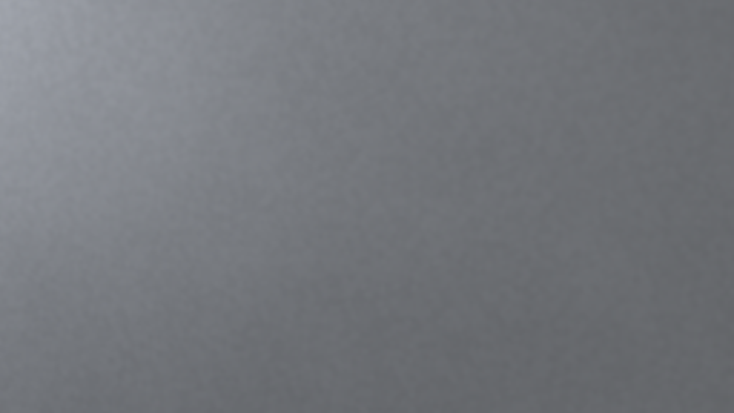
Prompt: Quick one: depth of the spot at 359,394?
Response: Approx. 9.6 centimeters.

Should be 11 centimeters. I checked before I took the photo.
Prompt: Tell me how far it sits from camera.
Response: 11 centimeters.

